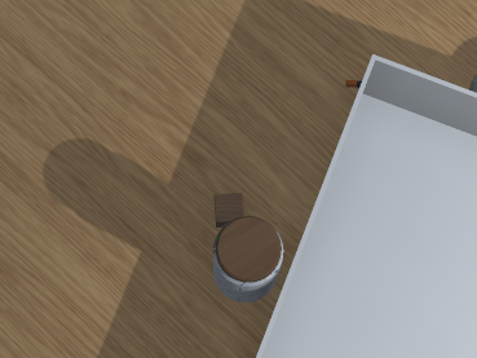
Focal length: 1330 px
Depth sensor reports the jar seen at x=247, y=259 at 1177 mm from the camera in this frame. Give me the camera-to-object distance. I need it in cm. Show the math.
Depth = 117.7 cm (given)
Answer: 117.7 cm
